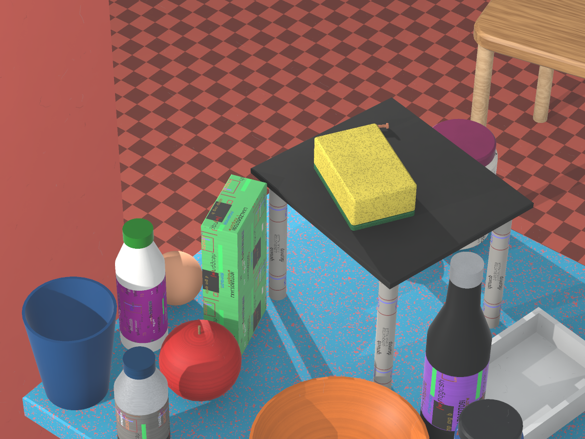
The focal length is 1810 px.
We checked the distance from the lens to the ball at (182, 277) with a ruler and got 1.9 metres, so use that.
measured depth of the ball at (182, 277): 1.9 metres
